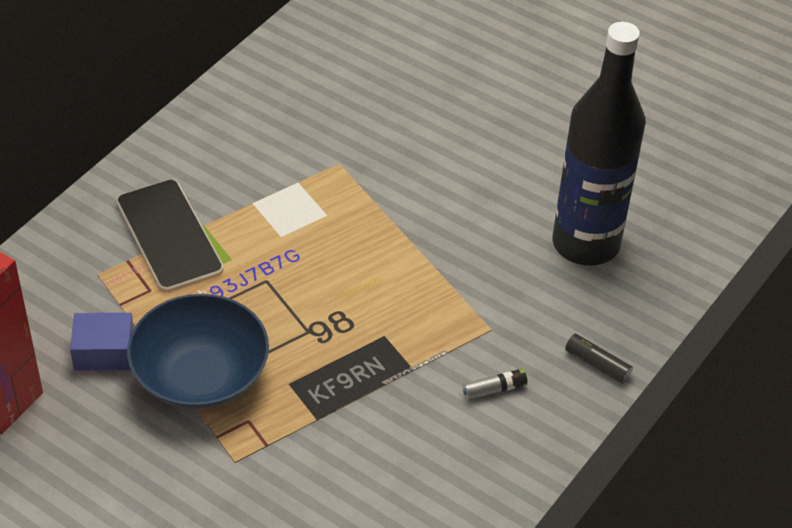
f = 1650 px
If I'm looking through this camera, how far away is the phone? Approximately 1.85 metres.
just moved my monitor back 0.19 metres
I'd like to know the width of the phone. Approximately 0.08 metres.
